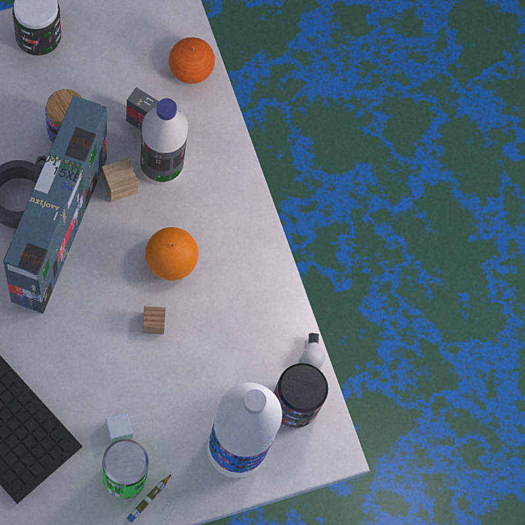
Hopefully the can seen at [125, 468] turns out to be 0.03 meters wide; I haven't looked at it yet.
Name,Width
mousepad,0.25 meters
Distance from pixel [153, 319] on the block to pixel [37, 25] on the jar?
0.51 meters

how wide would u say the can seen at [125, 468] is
0.06 meters

